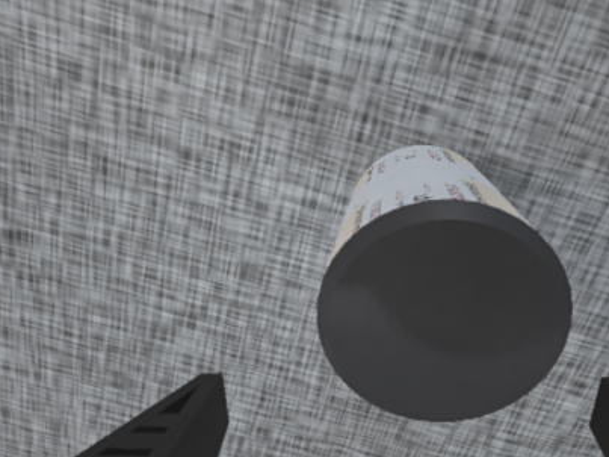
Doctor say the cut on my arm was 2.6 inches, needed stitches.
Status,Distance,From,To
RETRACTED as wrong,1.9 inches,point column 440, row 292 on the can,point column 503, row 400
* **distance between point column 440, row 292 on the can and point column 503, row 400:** 1.6 inches.
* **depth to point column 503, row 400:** 4.6 inches.
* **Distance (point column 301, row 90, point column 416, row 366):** 5.6 inches.
